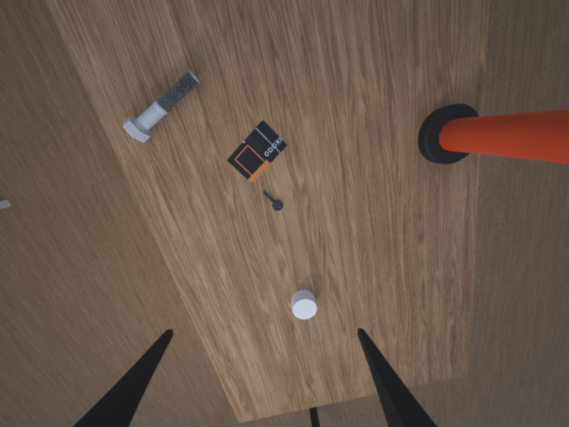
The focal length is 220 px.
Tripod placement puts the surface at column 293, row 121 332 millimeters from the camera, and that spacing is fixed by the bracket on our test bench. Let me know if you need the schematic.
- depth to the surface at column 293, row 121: 332 millimeters
